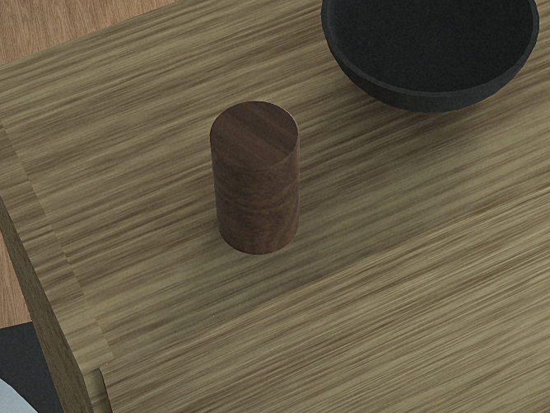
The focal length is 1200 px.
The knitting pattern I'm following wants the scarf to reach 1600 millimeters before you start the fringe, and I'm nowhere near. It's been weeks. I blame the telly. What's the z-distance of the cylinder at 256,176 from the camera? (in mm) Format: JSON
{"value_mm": 505}
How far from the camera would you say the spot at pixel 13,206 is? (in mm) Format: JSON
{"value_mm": 572}
